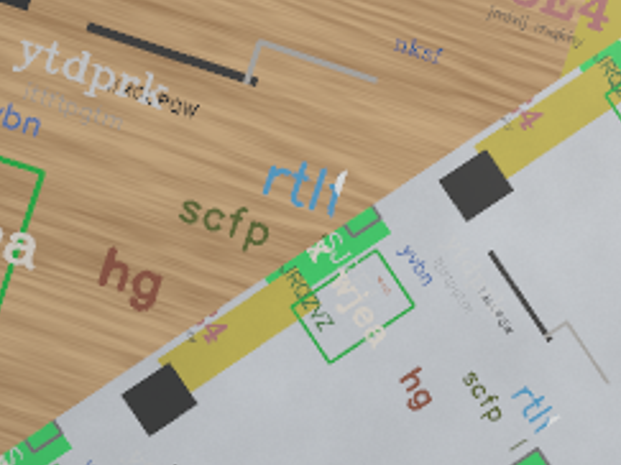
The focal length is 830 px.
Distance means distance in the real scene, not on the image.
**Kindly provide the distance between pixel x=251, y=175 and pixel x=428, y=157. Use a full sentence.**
Measured point to point, pixel x=251, y=175 and pixel x=428, y=157 are 4.9 centimeters apart.

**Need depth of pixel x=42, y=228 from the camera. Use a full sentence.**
The range from the camera to pixel x=42, y=228 is 24.5 centimeters.

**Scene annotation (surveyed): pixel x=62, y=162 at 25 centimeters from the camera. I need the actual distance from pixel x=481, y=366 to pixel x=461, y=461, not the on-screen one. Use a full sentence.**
Between pixel x=481, y=366 and pixel x=461, y=461, the distance is 2.7 centimeters.

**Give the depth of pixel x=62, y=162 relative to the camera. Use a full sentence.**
The distance between the lens and pixel x=62, y=162 is 25 centimeters.

